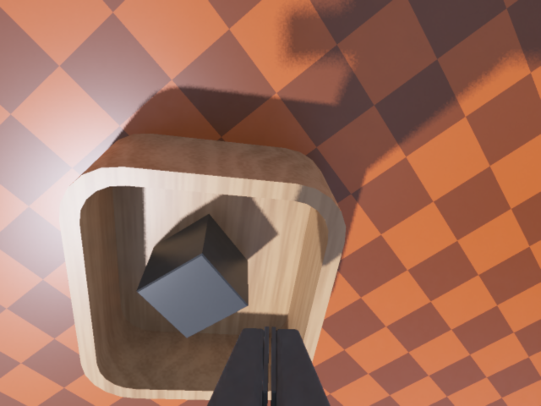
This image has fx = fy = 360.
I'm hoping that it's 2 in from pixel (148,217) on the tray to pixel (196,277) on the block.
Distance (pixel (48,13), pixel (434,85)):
5.4 in
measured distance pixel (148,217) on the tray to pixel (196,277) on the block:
1.5 in
